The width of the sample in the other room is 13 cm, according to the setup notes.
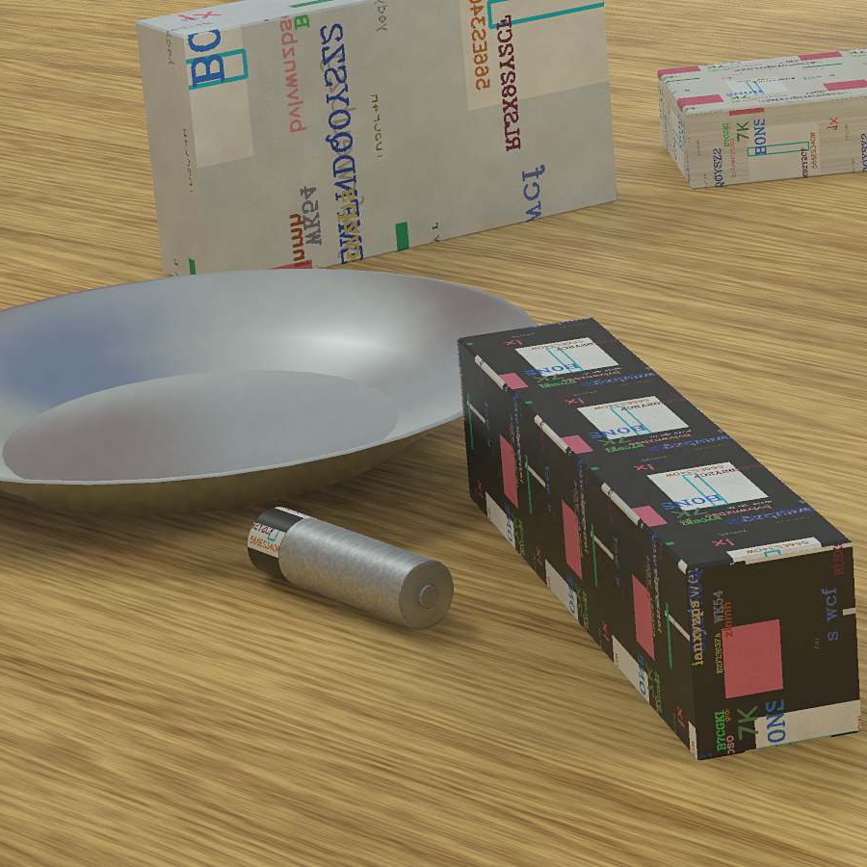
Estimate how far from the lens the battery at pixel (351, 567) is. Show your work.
Real size: about 1.8 cm
Endpoints: (338, 599), (362, 534)
Size in pixels = sqrt((362 - 338)^2 + (599 - 534)^2) = 69 px
Focal length: about 3520 px
Distance from the camera = focal length * real size / size in pixels = 3520 * 1.8 / 69 = 91.8 cm
